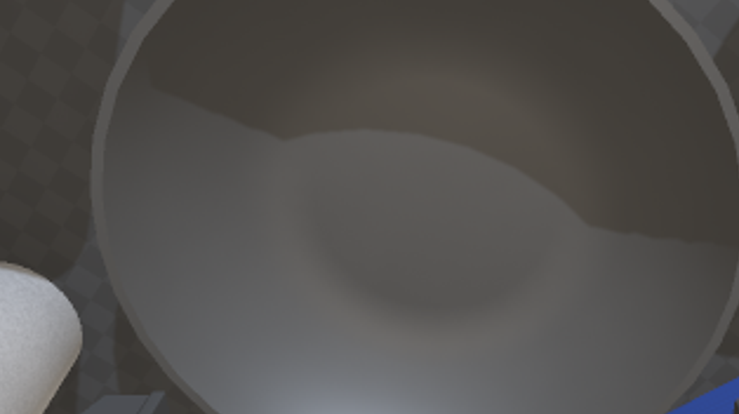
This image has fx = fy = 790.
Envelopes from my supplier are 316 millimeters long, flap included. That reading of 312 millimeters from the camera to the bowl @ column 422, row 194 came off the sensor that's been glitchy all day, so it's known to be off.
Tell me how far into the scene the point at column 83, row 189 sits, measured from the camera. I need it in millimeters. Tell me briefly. Looks like 262 millimeters.
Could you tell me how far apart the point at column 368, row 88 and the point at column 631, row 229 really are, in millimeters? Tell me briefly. Just about 87 millimeters.
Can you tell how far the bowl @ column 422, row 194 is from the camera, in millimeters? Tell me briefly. Roughly 238 millimeters from the viewpoint.
